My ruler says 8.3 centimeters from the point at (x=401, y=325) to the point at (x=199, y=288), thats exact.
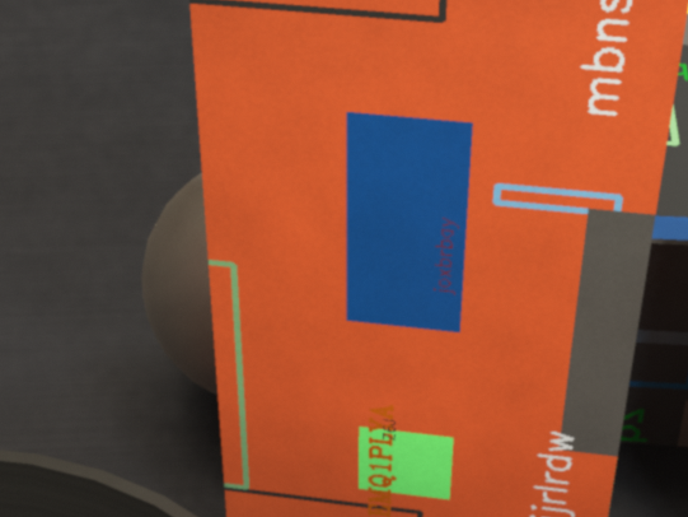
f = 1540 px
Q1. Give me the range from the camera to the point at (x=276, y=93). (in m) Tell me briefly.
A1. 0.265 m.

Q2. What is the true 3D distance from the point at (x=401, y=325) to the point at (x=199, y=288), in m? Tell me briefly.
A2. Using the given value, 0.083 m.

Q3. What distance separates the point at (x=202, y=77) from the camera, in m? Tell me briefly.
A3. That's 0.266 m.

